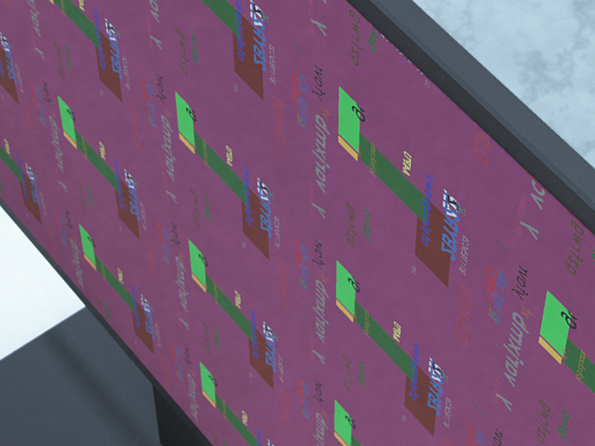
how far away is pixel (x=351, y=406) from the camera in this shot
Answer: 26 inches
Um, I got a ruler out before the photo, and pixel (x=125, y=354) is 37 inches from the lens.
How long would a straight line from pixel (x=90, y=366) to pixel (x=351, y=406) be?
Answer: 12 inches
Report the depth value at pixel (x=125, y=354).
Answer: 37 inches
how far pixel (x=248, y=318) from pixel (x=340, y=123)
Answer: 6 inches
